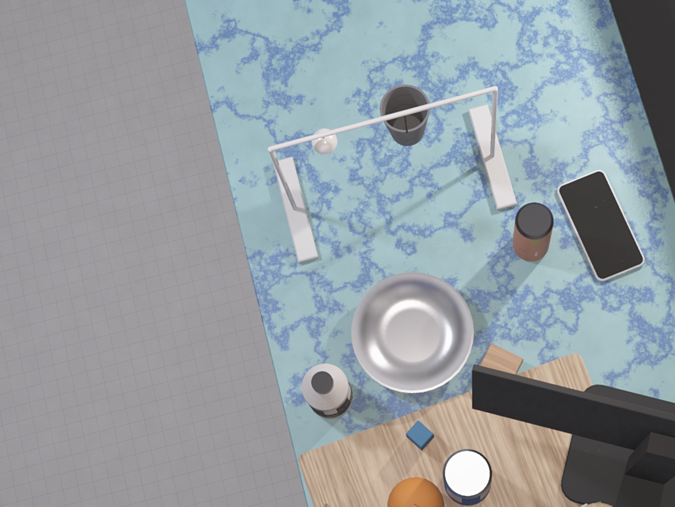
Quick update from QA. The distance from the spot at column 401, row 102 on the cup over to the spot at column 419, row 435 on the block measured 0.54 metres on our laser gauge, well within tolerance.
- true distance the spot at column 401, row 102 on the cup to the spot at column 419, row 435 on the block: 0.54 metres
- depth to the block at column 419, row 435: 2.45 metres
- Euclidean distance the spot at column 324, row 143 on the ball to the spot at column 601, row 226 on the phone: 0.55 metres
